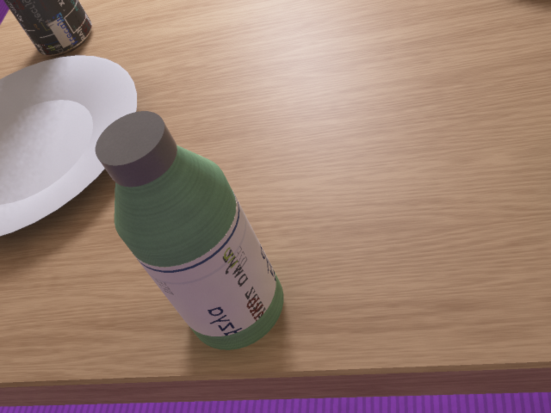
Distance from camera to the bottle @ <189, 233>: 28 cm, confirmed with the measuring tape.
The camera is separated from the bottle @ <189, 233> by 28 cm.
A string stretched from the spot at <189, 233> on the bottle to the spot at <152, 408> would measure 88 cm.
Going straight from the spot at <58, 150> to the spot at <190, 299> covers 23 cm.
